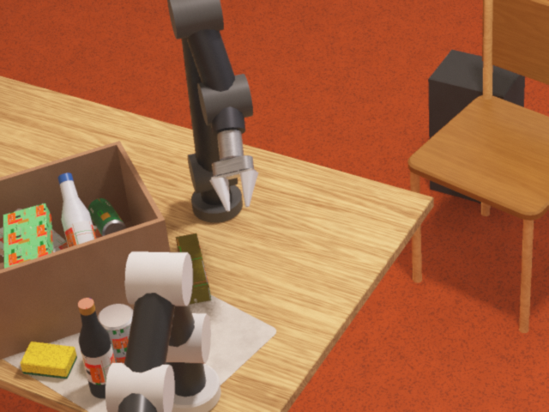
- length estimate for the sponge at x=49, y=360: 0.1 m
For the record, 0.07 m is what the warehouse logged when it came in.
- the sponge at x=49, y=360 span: 0.07 m
